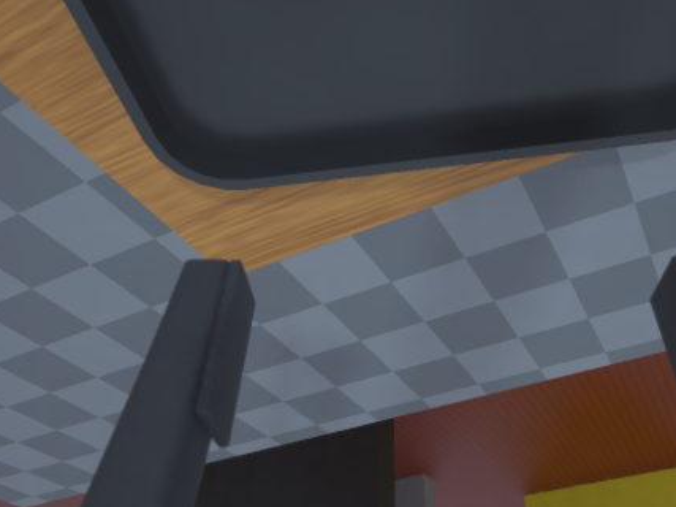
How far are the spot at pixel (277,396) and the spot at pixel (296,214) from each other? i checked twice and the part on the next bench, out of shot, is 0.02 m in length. About 0.237 m.
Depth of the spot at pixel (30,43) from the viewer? The spot at pixel (30,43) sits about 0.284 m away.
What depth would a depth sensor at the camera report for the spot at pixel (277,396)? Roughly 0.545 m from the viewpoint.
